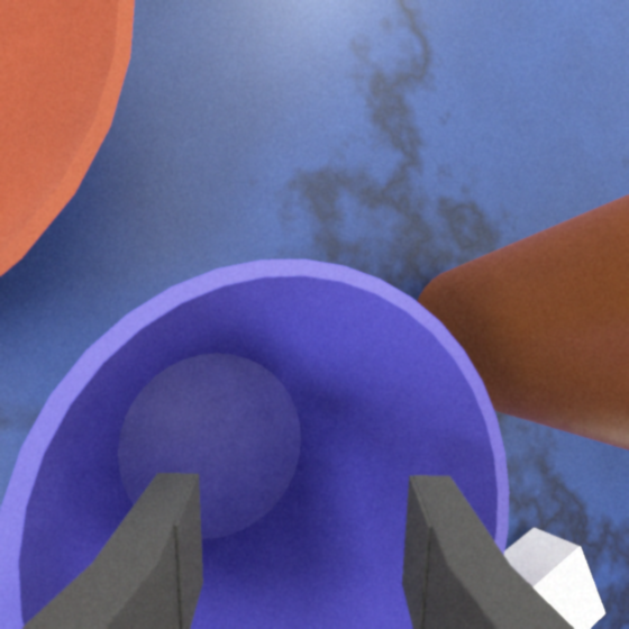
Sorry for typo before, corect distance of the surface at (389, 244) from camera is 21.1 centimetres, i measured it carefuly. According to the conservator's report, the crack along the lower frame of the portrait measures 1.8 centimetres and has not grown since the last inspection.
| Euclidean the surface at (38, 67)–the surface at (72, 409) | 11.1 centimetres |
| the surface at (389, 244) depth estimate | 21.1 centimetres |
